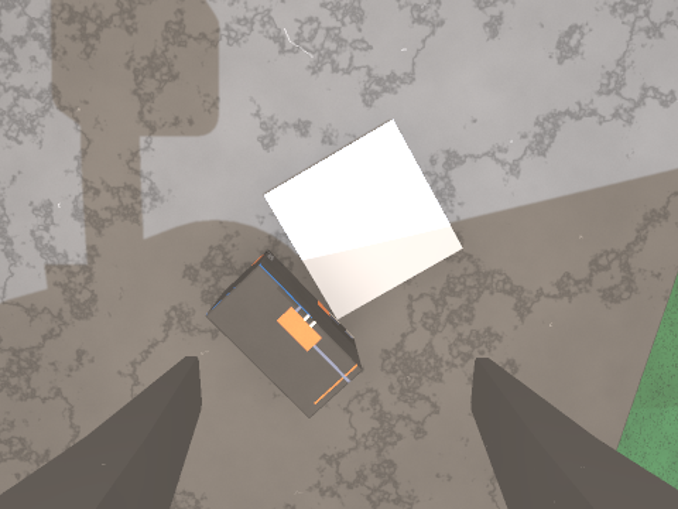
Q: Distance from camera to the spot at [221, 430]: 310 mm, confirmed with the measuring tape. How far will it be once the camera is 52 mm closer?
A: 258 mm
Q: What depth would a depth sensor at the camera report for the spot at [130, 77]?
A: 280 mm
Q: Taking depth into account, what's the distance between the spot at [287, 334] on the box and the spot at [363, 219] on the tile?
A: 80 mm
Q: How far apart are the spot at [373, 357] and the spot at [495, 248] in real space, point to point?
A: 93 mm
